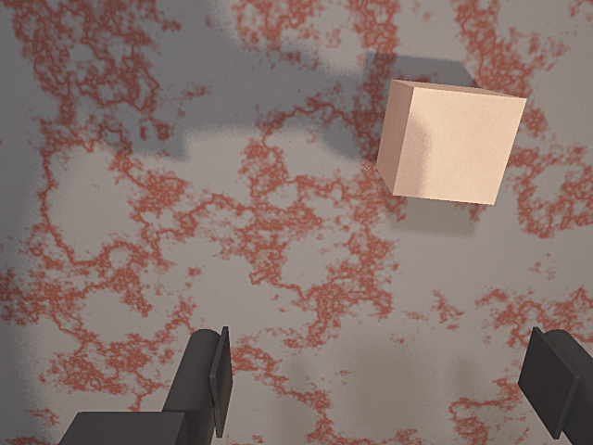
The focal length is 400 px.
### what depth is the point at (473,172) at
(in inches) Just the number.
6

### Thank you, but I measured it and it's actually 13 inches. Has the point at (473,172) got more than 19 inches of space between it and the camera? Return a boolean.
False

